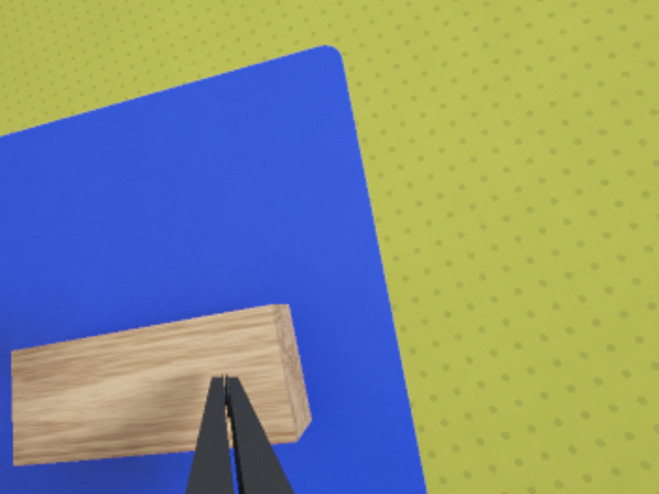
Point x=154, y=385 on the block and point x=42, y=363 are 0.067 meters apart.
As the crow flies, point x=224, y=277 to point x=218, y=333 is 0.049 meters.
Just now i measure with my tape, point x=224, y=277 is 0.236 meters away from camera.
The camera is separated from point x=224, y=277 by 0.236 meters.
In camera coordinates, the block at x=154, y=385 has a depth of 0.197 meters.
